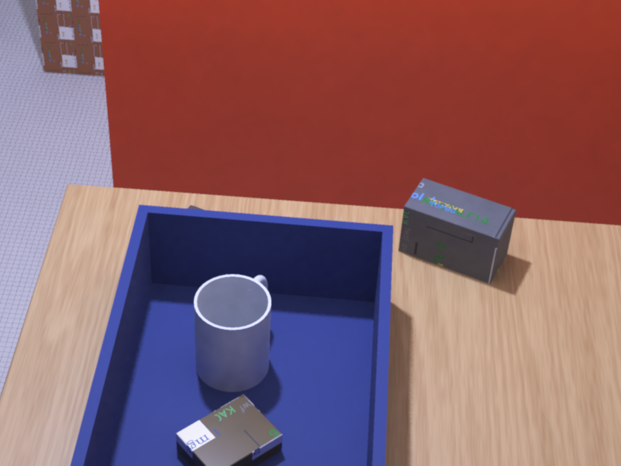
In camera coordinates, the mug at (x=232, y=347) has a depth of 1.37 m.
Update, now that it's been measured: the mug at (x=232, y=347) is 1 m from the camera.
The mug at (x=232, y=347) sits 1 m from the camera.
